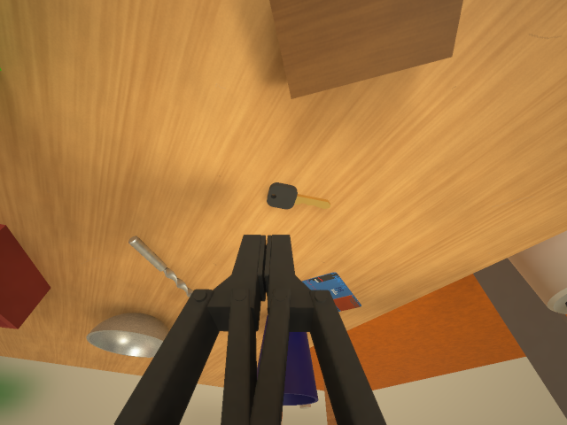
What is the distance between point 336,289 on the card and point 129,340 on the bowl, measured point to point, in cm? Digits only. 30.4
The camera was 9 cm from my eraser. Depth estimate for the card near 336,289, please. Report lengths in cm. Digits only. 25.9
